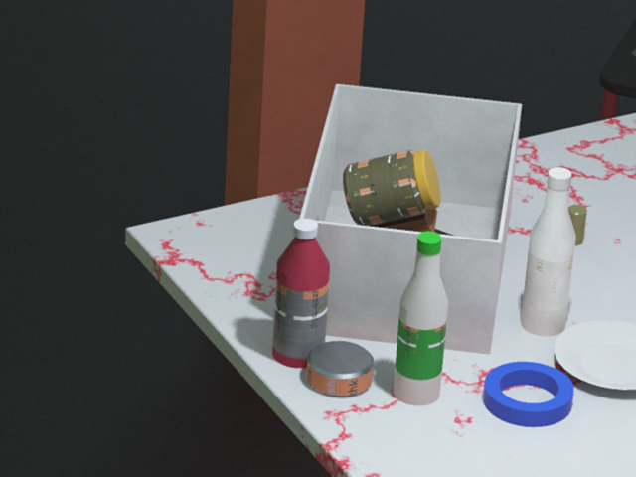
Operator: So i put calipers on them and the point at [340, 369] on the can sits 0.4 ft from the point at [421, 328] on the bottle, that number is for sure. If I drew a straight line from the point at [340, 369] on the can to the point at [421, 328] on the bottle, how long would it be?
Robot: 0.4 ft
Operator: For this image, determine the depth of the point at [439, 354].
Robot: around 10.9 ft
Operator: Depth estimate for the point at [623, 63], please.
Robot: around 17 ft
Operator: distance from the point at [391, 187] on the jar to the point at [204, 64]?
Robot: around 8.6 ft
